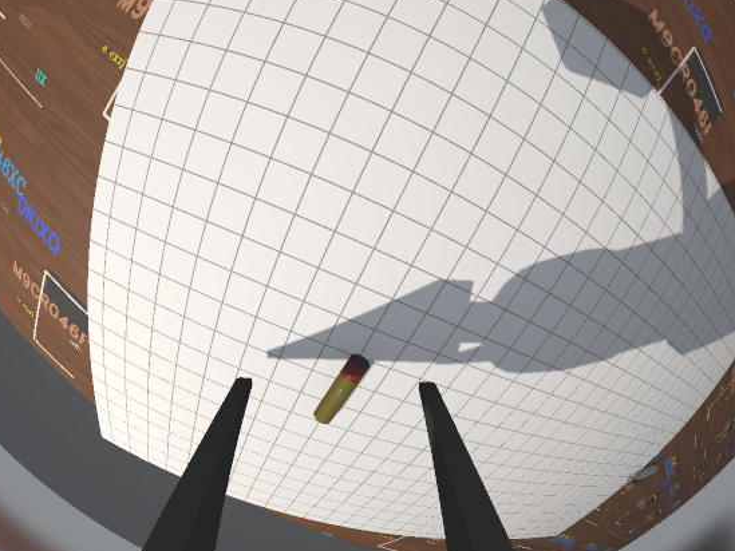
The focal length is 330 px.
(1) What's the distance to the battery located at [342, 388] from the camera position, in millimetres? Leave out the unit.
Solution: 152
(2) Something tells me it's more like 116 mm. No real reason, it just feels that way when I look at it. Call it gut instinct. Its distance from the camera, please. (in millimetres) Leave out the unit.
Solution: 152
